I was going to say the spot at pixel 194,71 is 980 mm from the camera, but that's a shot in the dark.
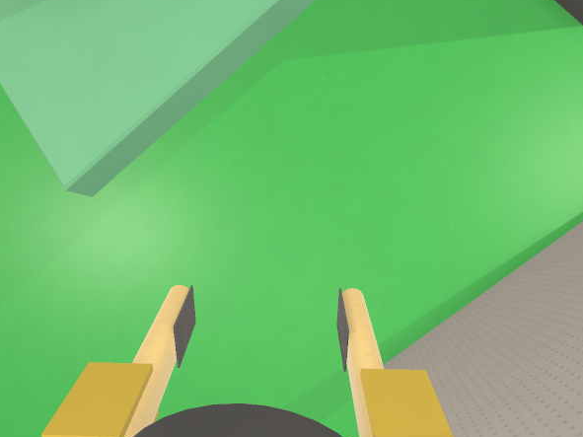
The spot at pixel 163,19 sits 270 mm from the camera.
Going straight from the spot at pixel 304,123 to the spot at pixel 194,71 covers 779 mm.
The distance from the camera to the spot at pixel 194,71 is 261 mm.
